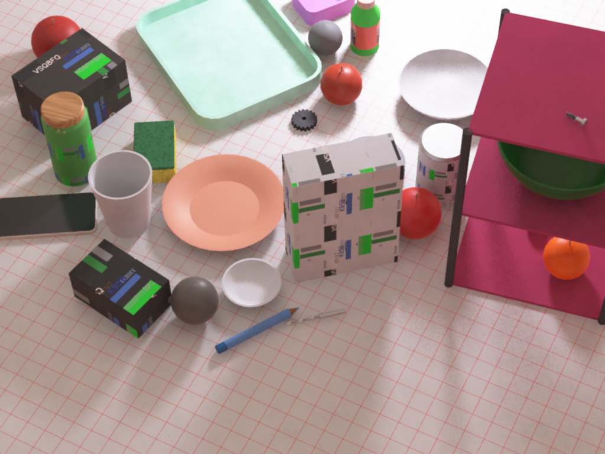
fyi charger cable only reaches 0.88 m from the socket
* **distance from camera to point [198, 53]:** 2.22 m
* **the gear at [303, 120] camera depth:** 2.12 m
